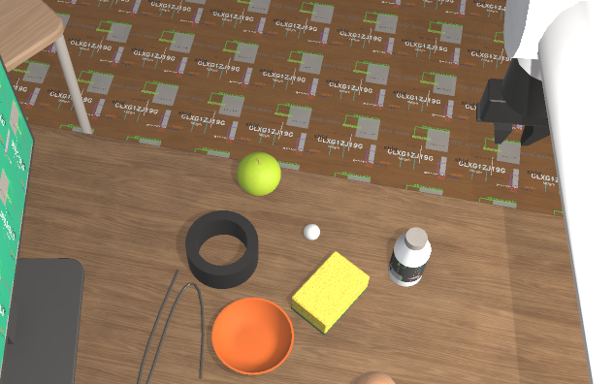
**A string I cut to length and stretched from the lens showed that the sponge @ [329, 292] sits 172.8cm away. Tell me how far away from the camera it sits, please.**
That's given as 172.8cm.

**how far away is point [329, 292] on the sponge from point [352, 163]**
I get 176.8cm.

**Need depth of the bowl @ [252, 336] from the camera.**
The camera is 172.5cm from the bowl @ [252, 336].

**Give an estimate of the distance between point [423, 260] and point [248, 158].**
I get 43.1cm.

